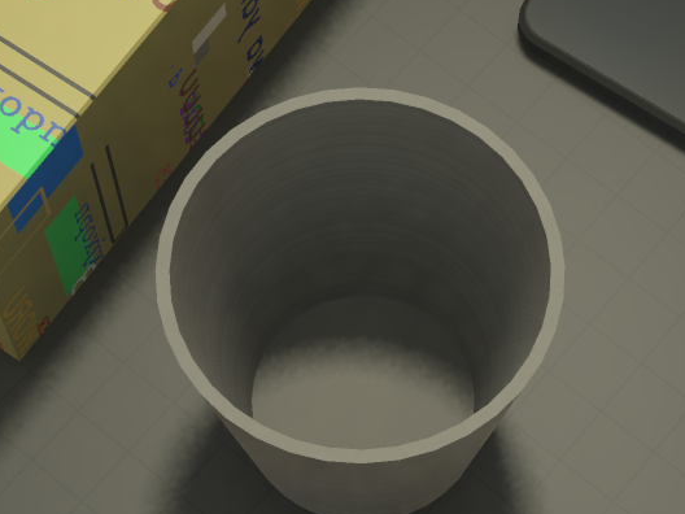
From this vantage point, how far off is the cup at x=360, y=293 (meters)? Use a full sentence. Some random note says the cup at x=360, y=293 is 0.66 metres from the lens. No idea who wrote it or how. The z-distance from the camera to the cup at x=360, y=293 is 0.549 metres.
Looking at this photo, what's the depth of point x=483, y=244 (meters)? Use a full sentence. The distance between the lens and point x=483, y=244 is 0.504 metres.
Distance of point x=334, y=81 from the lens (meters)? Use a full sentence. The distance from the camera to point x=334, y=81 is 0.58 metres.
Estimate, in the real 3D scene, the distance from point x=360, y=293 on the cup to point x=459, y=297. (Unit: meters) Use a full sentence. Measured point to point, point x=360, y=293 on the cup and point x=459, y=297 are 0.031 metres apart.
